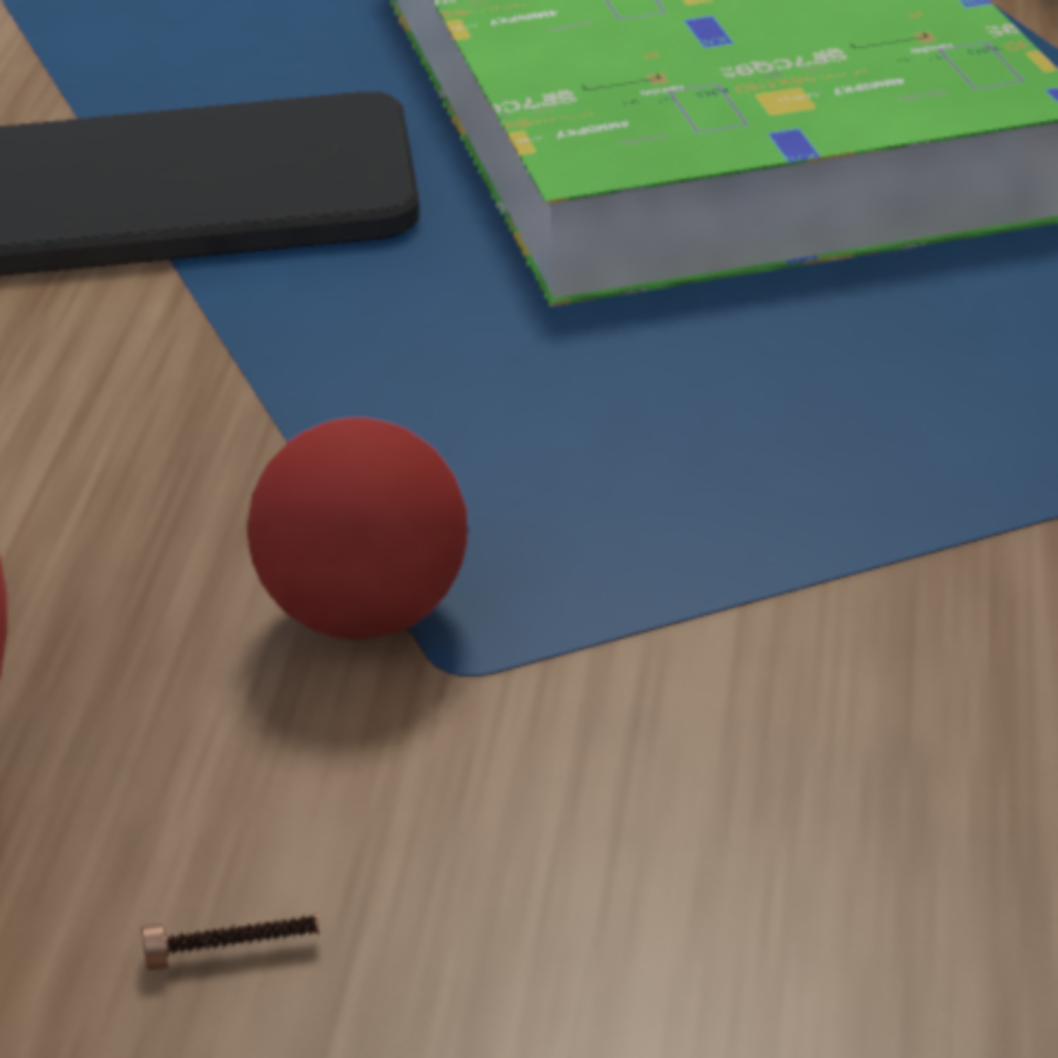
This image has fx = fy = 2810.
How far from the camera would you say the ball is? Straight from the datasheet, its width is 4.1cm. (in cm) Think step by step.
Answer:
True span ≈ 4.1 cm, as given
Edges: (247, 527), (466, 527)
Span in the image = 466 − 247 = 219 px
Depth = focal length × true span / span in the image = 2810 × 4.1 / 219 = 52.6 cm
